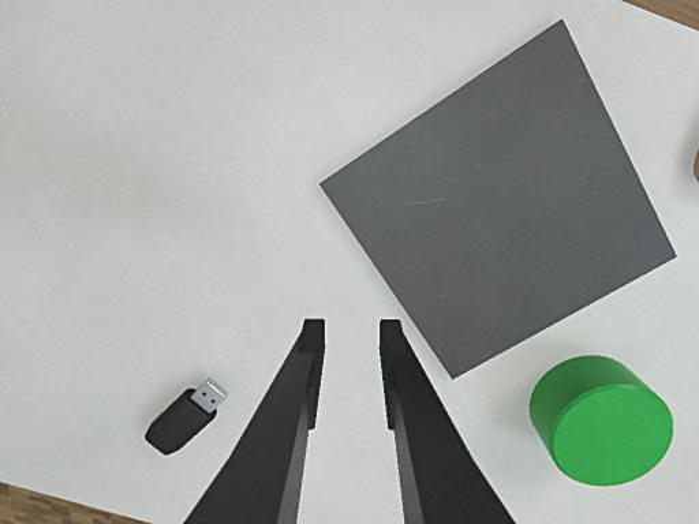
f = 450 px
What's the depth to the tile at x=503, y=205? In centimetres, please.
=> 18.1 cm from the camera.
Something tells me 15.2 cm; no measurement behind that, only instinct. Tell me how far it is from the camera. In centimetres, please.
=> Somewhere near 18.1 cm.
